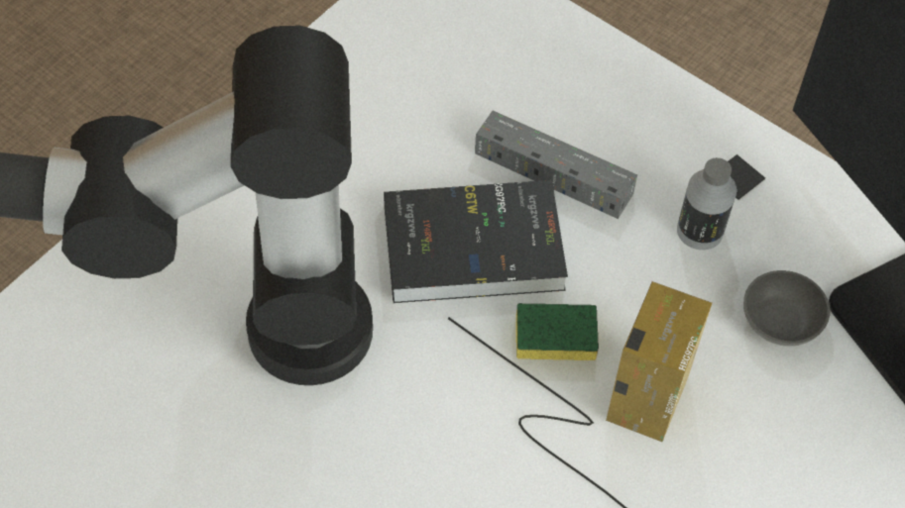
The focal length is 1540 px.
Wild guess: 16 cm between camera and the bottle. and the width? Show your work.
Depth ≈ 175.0 cm
Opposite edges: (685, 196), (730, 210)
Apparent size = sqrt((730 - 685)^2 + (210 - 196)^2) = 47 px
Real size = depth * apparent size / focal length = 175.0 * 47 / 1540 = 5.3 cm
